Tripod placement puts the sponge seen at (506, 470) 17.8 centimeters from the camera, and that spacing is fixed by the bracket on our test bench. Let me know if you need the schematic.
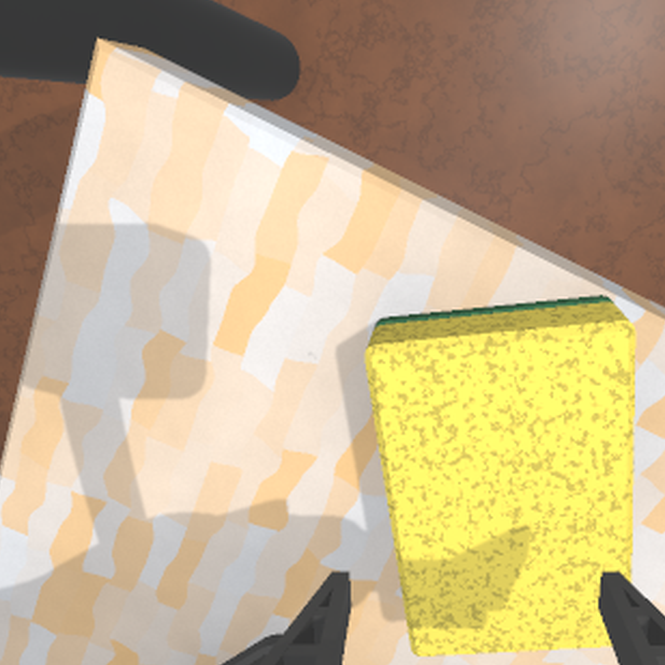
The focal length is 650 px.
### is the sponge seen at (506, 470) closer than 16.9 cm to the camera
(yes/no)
No.

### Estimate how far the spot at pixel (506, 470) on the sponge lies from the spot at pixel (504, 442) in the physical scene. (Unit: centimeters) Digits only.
0.9

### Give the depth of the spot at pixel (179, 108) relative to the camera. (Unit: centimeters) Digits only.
19.4

